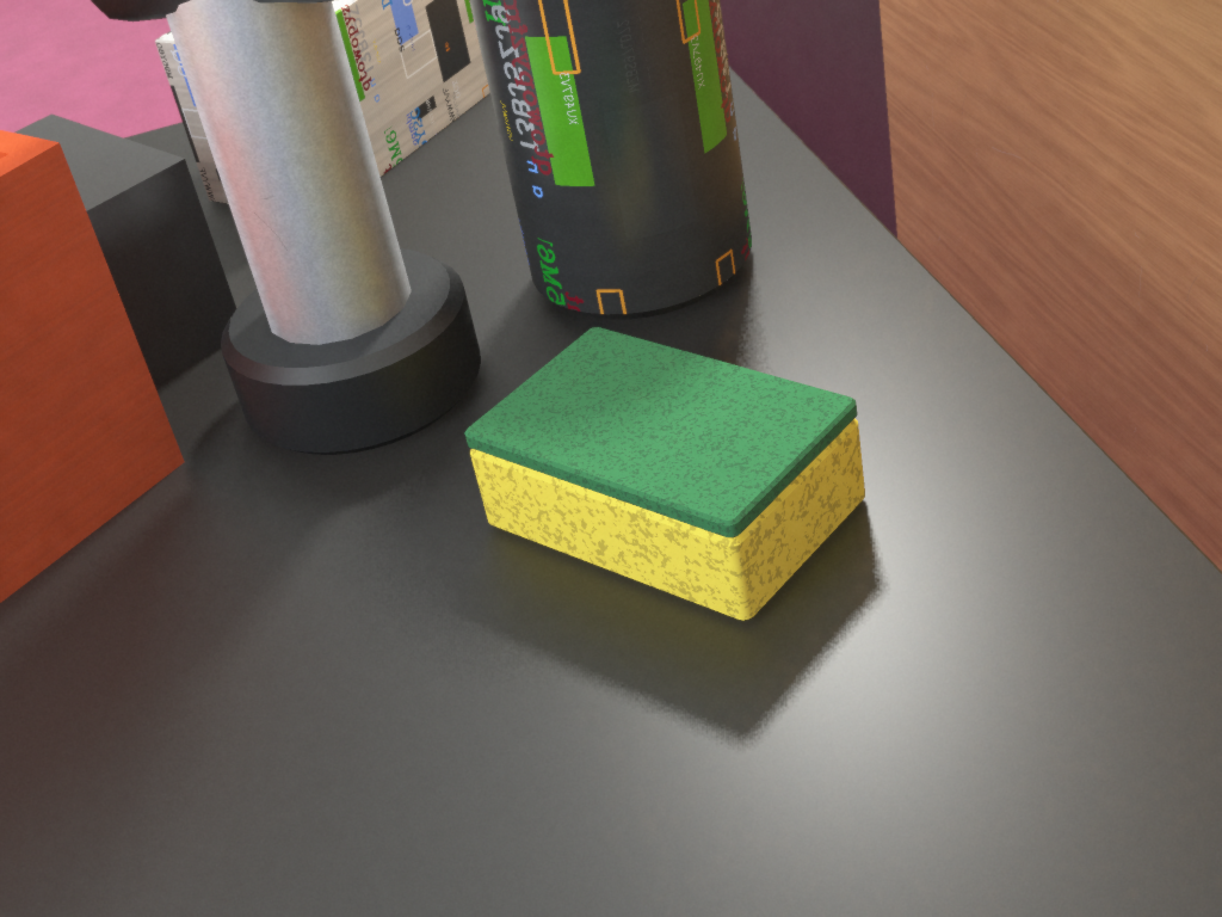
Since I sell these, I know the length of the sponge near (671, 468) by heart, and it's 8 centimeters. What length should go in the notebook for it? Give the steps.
Real span ≈ 8.0 cm (as stated)
No estimate is needed, so the answer is 8.0 cm.
